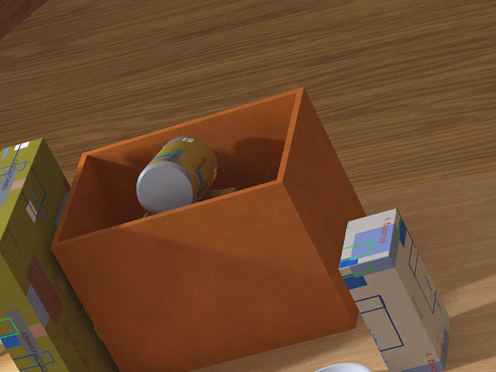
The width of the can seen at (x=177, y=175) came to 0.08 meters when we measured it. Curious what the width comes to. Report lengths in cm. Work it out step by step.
Actual size = 8.0 cm (from the question)
Answer: 8.0 cm
